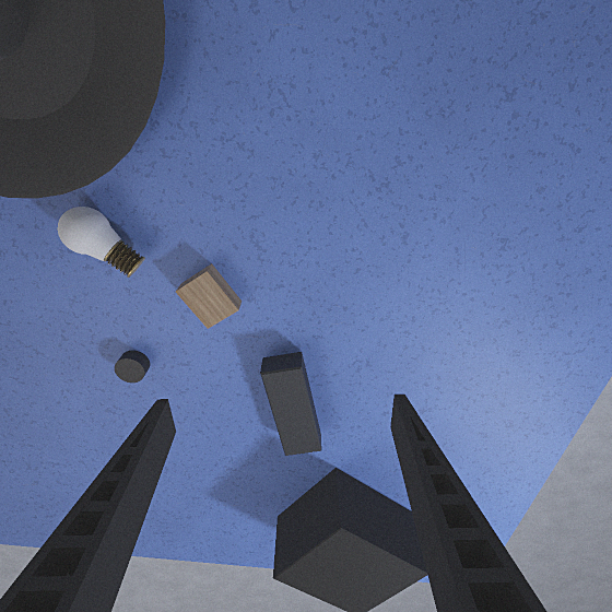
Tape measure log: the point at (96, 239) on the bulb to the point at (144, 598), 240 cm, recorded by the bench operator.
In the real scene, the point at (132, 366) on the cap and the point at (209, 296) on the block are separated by 11 cm, point to point.
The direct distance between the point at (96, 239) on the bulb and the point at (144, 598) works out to 240 cm.
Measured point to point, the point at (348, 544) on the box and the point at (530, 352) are 25 cm apart.
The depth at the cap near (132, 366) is 35 cm.
